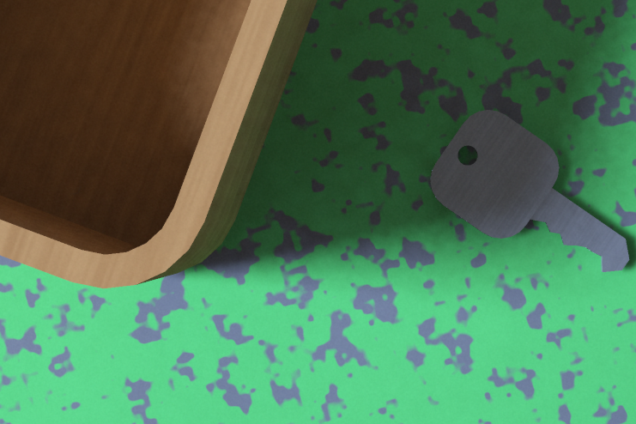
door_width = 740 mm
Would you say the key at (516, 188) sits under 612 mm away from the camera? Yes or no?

yes

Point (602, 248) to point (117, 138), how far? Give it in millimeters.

100

